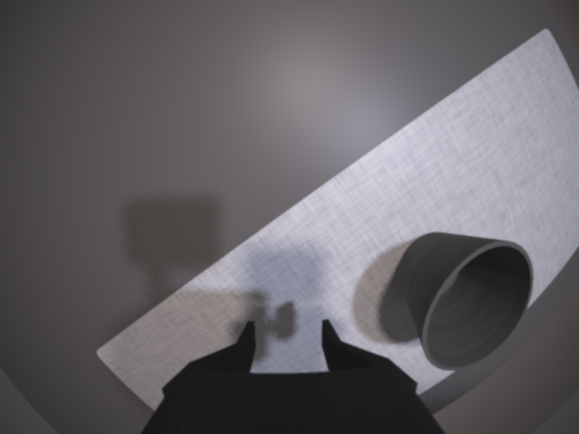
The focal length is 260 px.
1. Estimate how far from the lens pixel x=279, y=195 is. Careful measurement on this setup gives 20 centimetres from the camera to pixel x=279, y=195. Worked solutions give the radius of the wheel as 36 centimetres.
20 centimetres
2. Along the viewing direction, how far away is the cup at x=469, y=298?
18 centimetres
